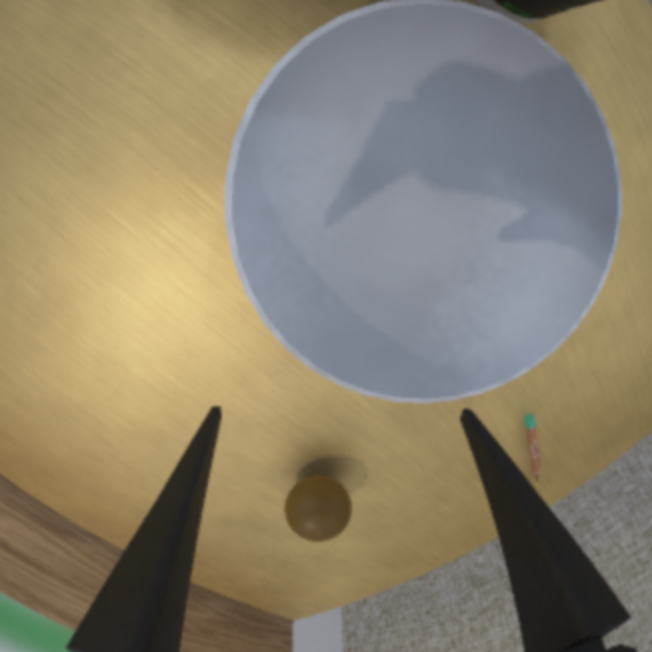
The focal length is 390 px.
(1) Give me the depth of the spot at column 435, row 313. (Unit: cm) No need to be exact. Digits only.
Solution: 23
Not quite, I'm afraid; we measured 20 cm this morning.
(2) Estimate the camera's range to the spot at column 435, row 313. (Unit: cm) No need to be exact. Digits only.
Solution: 20
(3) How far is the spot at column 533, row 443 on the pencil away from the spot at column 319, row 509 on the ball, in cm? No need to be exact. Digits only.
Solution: 17
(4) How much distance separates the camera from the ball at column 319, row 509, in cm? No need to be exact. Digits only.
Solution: 23
